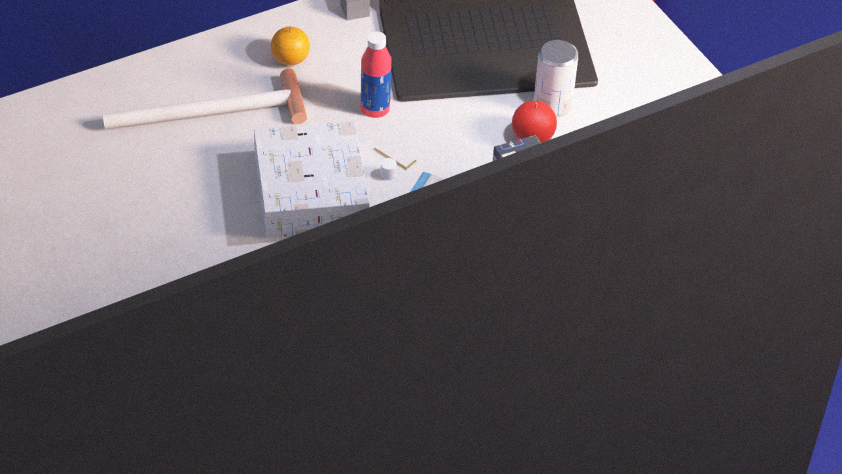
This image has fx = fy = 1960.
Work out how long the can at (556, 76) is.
Around 0.12 m long.

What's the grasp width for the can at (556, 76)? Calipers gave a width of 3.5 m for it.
It looks closer to 0.06 m, so I'd double-check that 3.5 m.

